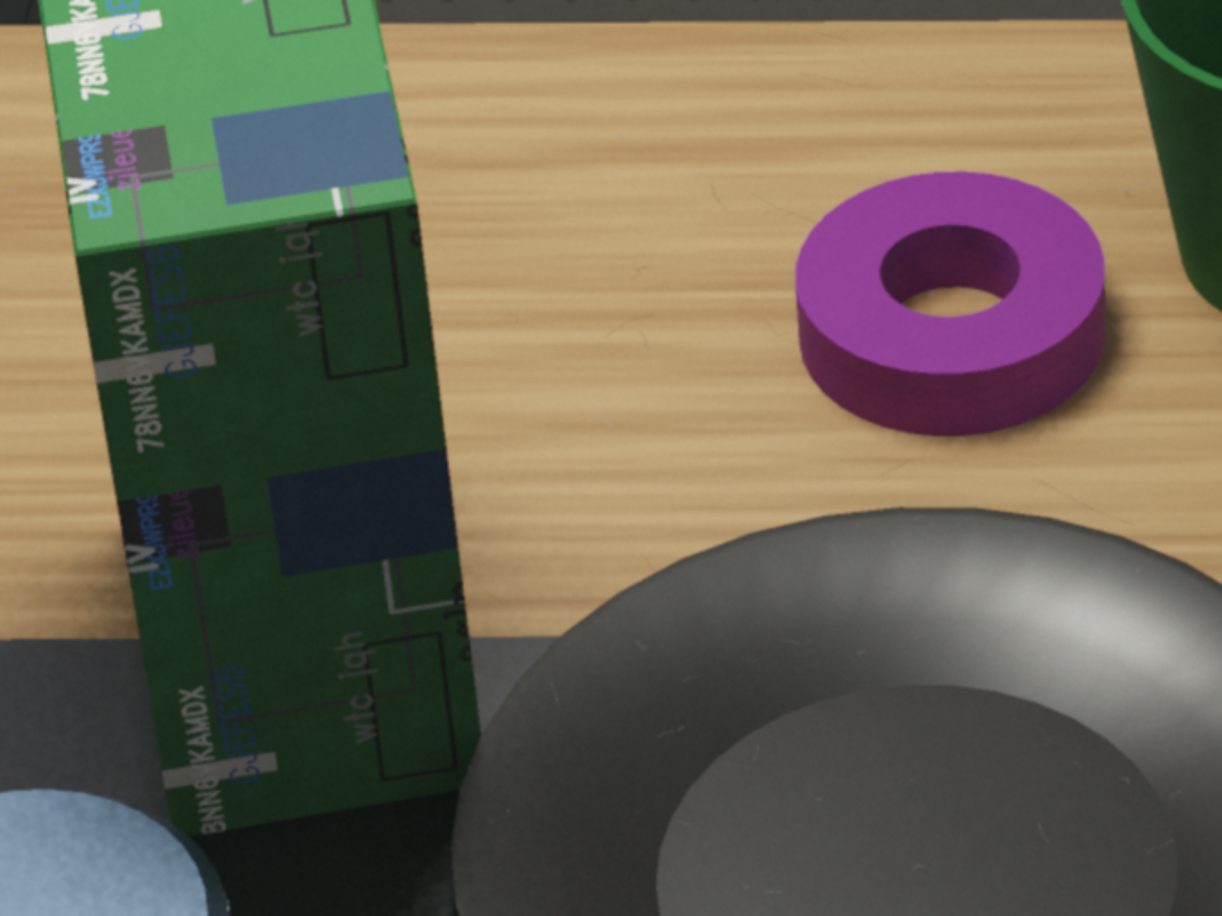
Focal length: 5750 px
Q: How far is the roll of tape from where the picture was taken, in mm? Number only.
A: 1281
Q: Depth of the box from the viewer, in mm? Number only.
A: 1118
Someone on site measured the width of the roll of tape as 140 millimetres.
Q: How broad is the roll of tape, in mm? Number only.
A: 140
